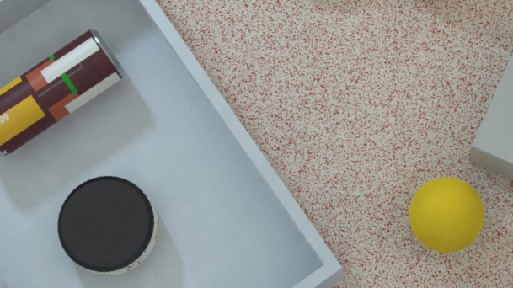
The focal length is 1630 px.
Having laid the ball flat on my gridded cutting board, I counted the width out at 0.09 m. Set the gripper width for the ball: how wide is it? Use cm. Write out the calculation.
True span ≈ 9.0 cm, as given
No estimate is needed, so the answer is 9.0 cm.
